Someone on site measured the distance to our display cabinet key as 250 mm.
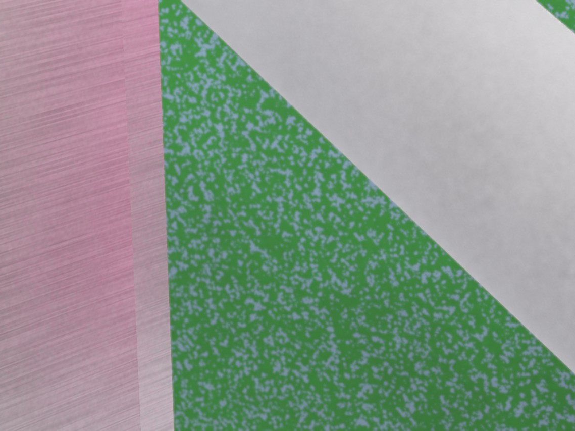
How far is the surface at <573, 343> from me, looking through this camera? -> 426 mm
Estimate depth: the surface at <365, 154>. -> 453 mm
